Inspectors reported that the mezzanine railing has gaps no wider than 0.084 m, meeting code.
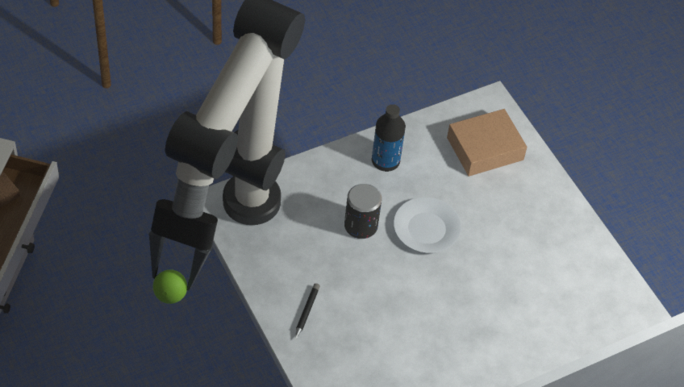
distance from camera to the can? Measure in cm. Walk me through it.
True size ≈ 12.3 cm
Edge pixels: (360, 238), (366, 184)
Size in pixels = sqrt((366 - 360)^2 + (238 - 184)^2) = 54 px
Focal length ≈ 1460 px
Distance = focal length * true size / size in pixels = 1460 * 12.3 / 54 = 332.6 cm
